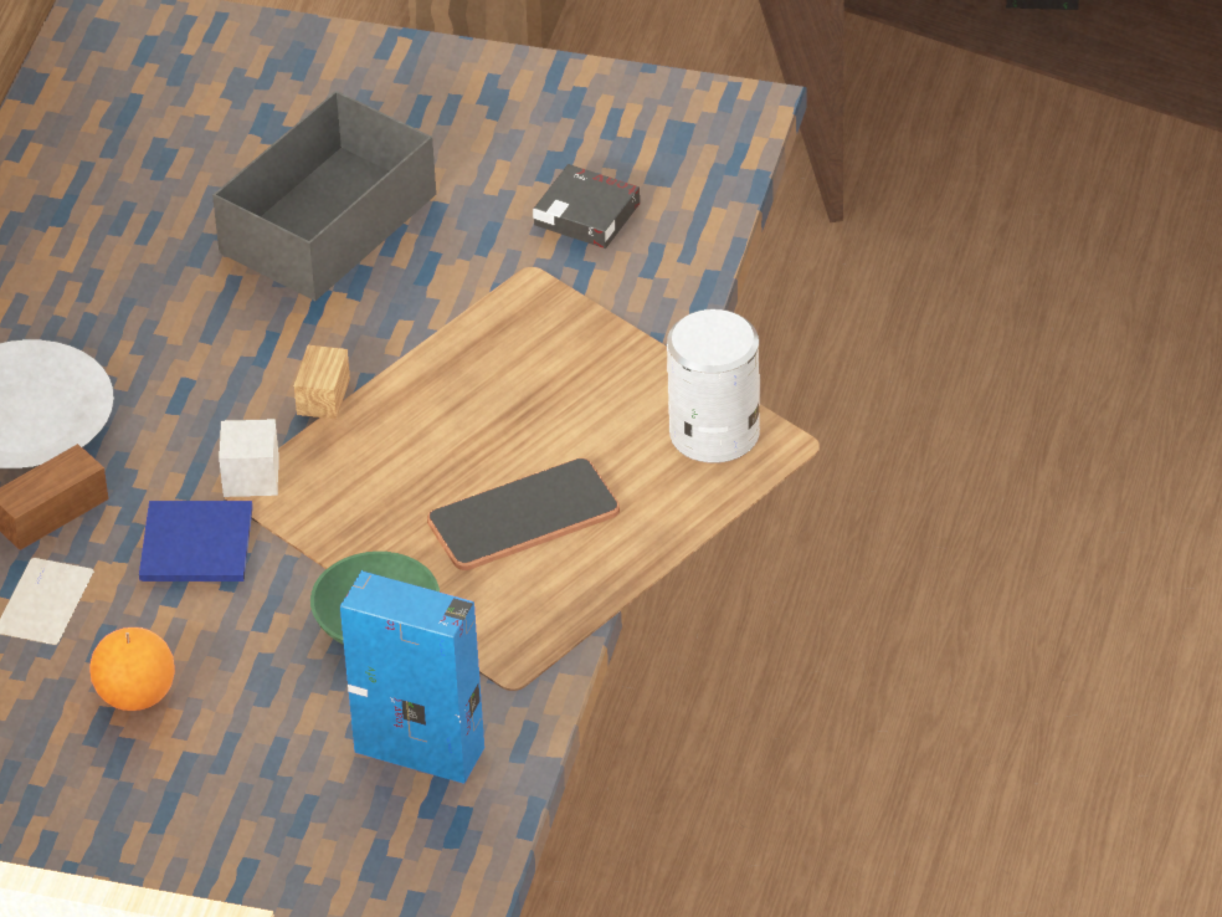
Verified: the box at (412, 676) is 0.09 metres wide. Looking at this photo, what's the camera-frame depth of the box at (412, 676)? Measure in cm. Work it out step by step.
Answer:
Actual span = 9.0 cm (as stated)
Edges: (348, 682), (478, 673)
Apparent span = sqrt((478 - 348)^2 + (682 - 673)^2) = 130 px
Focal length ≈ 4990 px
Distance from the camera = focal length * actual span / apparent span = 4990 * 9.0 / 130 = 345.5 cm
